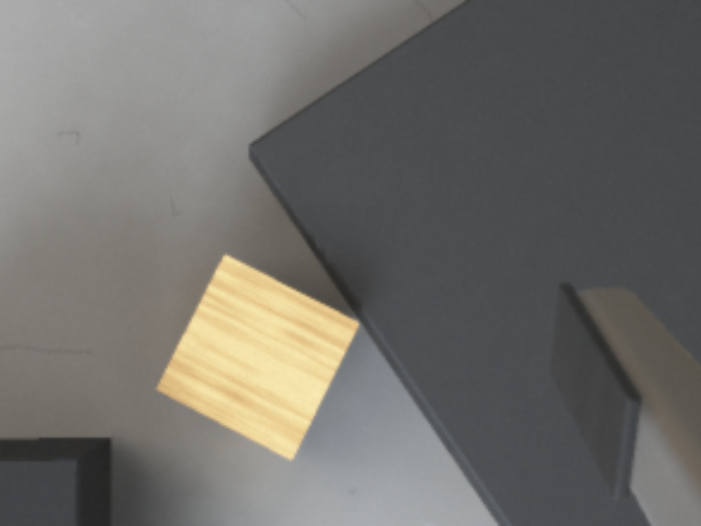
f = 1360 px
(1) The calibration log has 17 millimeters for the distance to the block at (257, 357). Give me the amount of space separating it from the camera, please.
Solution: I think there's been a mix-up: it looks like 312 millimeters, not 17 millimeters.
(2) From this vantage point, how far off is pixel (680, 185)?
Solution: roughly 331 millimeters
